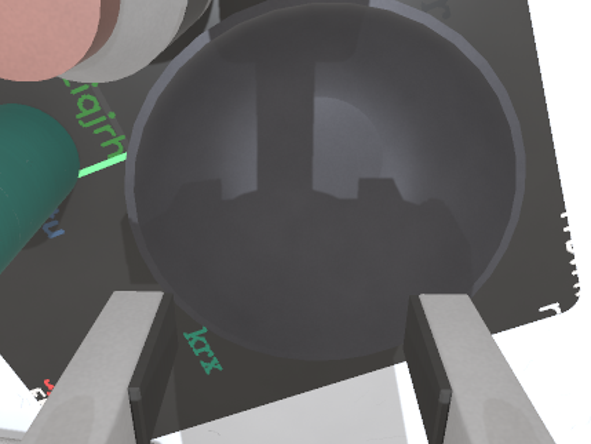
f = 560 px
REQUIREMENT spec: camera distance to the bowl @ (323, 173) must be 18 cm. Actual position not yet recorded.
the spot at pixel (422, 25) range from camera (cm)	16
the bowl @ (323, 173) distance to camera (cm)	22
